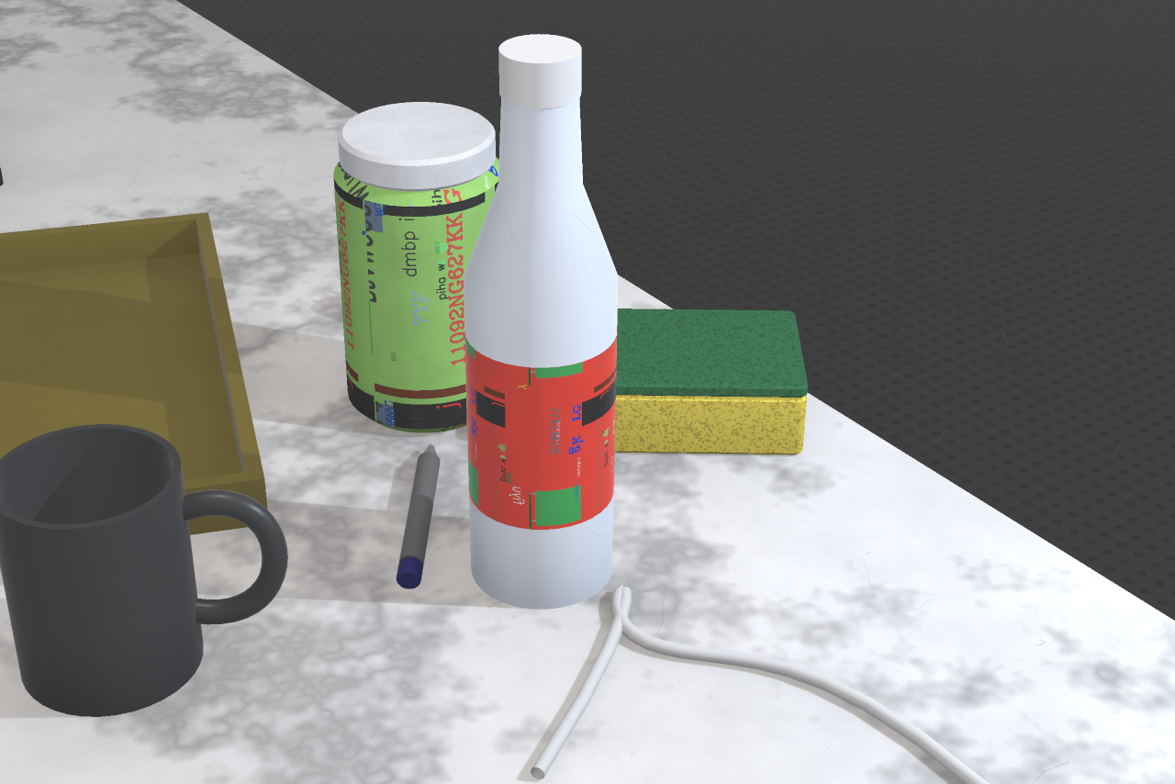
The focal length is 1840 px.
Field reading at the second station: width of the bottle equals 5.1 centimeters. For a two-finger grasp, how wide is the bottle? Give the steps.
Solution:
Physical span = 5.1 cm, as given
No estimate is needed, so the answer is 5.1 cm.
